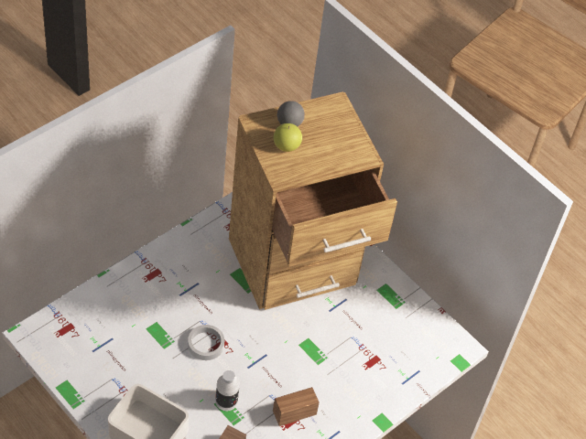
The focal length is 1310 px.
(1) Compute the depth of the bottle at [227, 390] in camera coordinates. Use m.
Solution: 3.19 m
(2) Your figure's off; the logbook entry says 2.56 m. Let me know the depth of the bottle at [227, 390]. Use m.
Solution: 2.56 m
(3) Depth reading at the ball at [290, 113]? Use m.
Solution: 2.51 m
